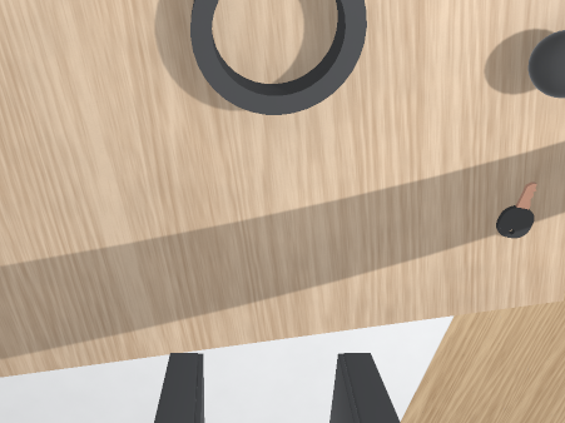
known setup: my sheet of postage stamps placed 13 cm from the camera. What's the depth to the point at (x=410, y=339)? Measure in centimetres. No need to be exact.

51 cm

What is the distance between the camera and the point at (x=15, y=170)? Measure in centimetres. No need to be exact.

40 cm

